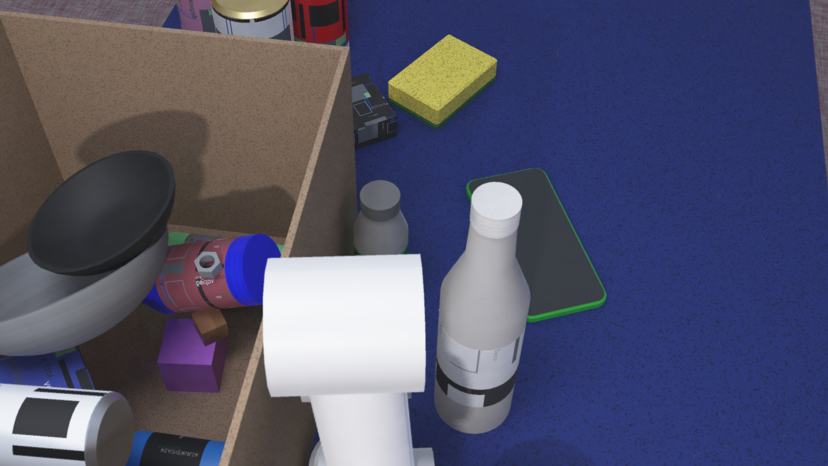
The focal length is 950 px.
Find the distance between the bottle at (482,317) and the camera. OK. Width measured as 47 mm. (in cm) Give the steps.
Physical size ≈ 4.7 cm (your figure)
Edge pixels: (439, 304), (528, 310)
Size in pixels = sqrt((528 - 439)^2 + (310 - 304)^2) = 89 px
Depth = focal length * physical size / size in pixels = 950 * 4.7 / 89 = 50.2 cm
